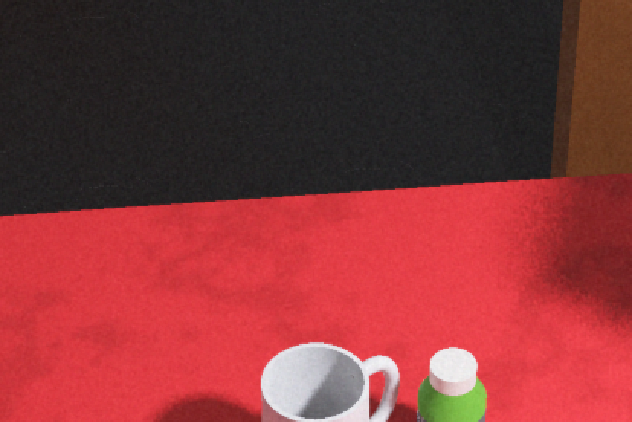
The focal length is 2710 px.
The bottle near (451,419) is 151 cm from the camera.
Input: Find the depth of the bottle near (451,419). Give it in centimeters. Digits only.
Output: 151
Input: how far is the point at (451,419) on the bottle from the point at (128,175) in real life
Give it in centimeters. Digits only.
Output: 144
